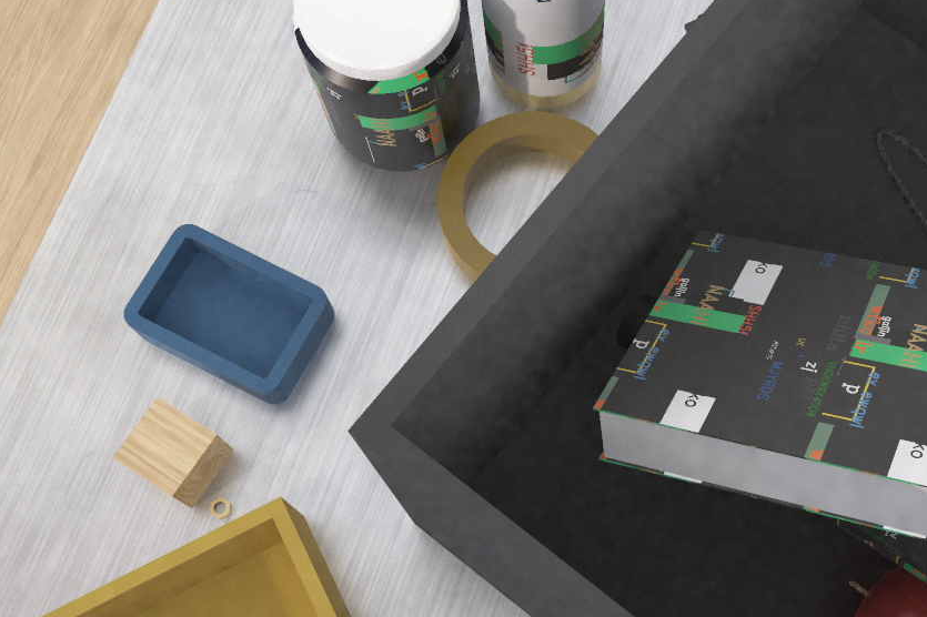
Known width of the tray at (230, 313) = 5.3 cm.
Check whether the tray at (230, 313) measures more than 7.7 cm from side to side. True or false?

False

